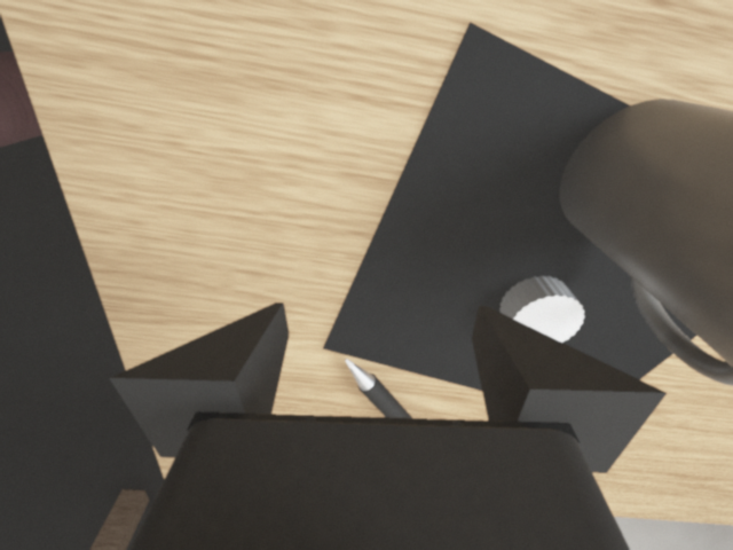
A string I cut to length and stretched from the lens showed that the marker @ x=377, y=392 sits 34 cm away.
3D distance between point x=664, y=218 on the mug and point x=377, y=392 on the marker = 26 cm.
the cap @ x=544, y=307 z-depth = 27 cm.
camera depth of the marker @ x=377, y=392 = 34 cm.
